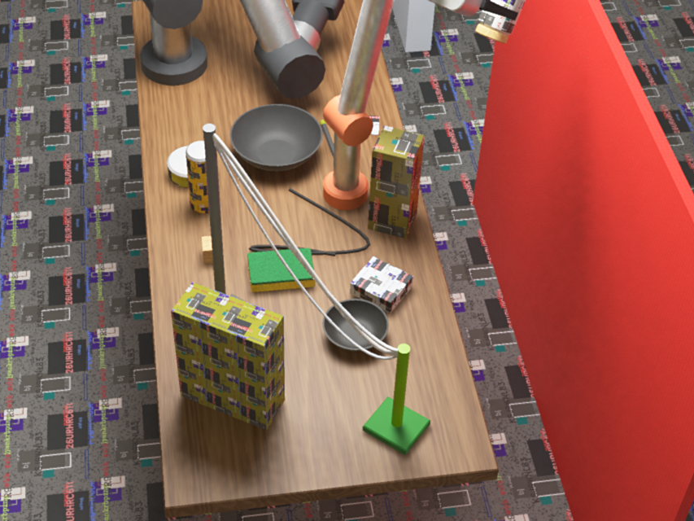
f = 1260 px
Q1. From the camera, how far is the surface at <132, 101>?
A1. ~3.58 metres

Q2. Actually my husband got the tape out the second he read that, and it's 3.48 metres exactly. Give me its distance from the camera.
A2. 3.48 metres

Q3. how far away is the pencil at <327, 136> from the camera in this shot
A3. ~2.34 metres

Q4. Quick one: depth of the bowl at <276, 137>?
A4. ~2.34 metres

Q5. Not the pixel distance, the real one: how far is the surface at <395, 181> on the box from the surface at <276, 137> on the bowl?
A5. ~0.34 metres

